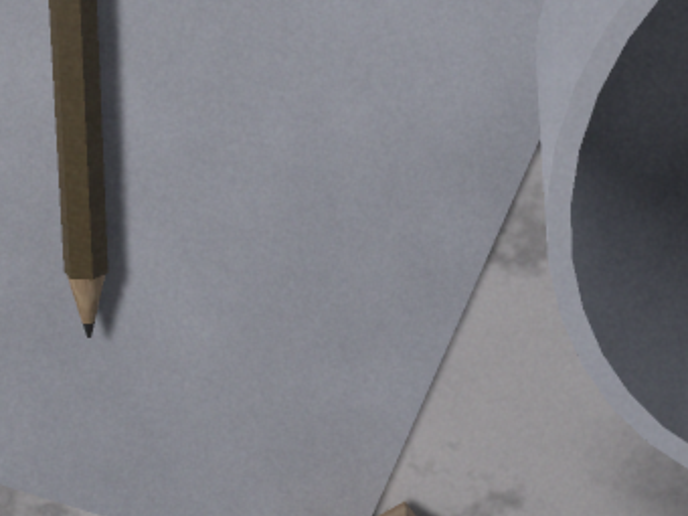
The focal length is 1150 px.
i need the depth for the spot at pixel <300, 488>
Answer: 28.1 cm
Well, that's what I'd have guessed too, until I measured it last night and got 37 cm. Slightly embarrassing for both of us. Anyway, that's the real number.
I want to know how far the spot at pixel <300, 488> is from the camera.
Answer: 37 cm
